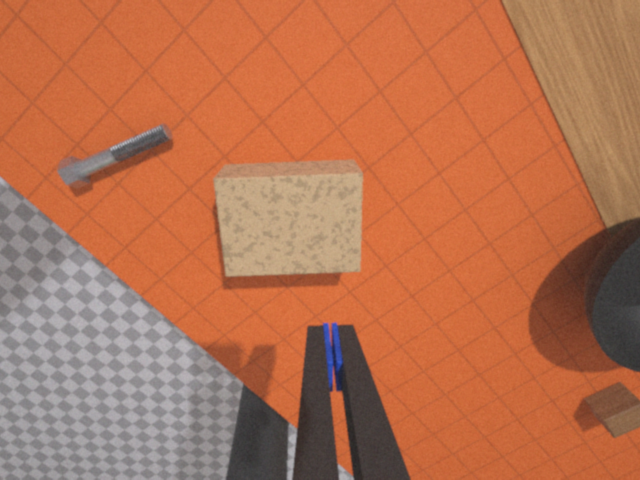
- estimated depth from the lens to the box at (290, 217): 0.21 m
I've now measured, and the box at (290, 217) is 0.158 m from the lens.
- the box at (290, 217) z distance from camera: 0.158 m
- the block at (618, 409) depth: 0.227 m
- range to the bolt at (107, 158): 0.163 m
